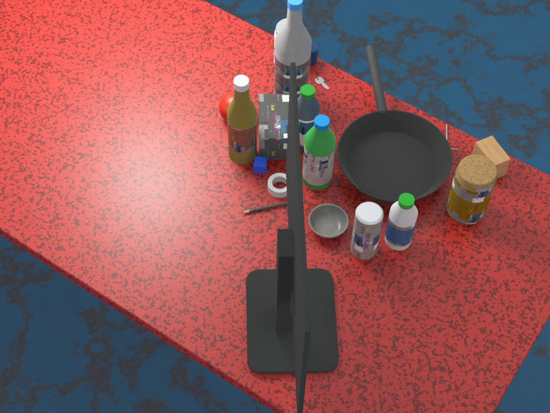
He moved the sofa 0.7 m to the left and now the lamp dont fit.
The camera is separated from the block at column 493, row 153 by 2.1 m.
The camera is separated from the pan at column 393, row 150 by 2.1 m.
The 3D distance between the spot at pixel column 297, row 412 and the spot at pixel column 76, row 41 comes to 1.1 m.
